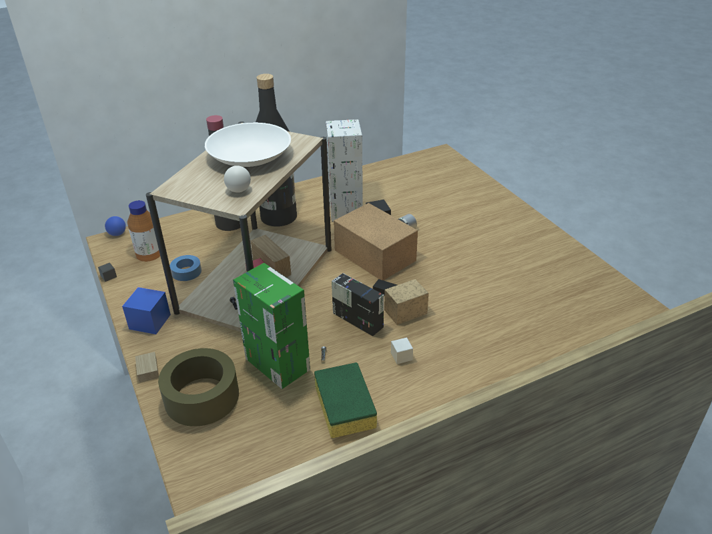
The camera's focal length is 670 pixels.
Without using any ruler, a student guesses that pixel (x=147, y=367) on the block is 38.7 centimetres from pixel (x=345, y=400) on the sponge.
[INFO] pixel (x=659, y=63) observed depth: 368.8 centimetres
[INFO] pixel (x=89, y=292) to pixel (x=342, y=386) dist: 147.5 centimetres
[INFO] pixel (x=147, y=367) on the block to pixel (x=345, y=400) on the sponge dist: 31.9 centimetres
